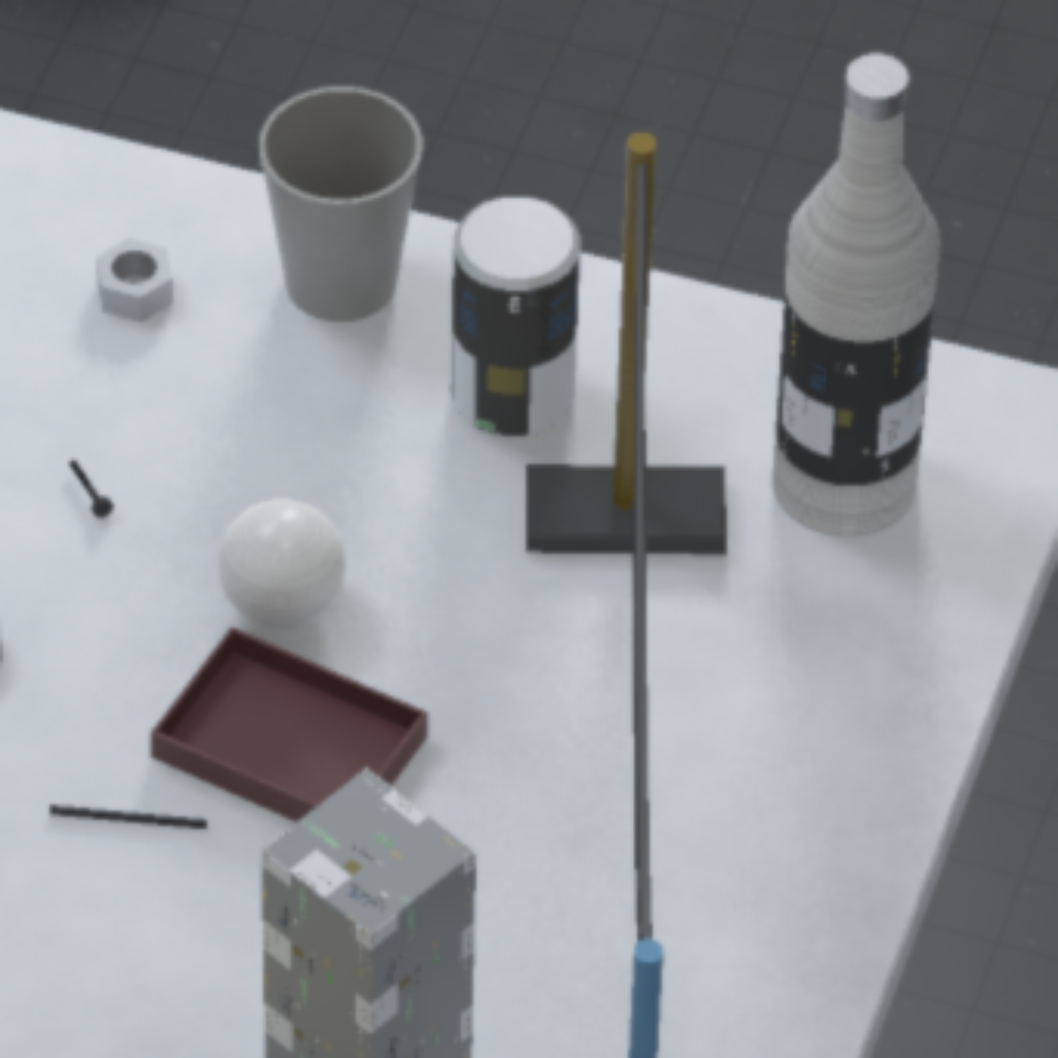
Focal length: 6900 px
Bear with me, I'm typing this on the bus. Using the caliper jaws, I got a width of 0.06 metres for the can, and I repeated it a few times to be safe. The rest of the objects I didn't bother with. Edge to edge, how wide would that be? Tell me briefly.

0.06 metres wide.

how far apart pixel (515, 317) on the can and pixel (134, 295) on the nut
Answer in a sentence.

I get 0.22 metres.

